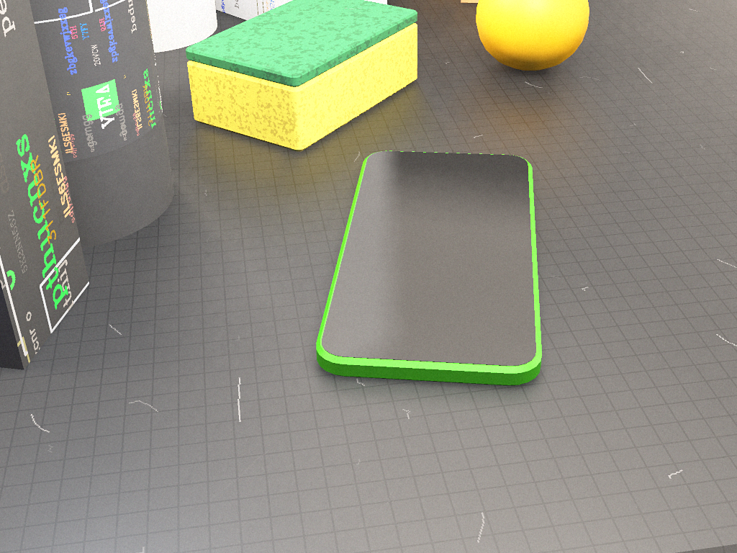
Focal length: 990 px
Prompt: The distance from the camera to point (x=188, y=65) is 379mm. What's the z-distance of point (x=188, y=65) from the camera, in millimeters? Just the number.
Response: 379

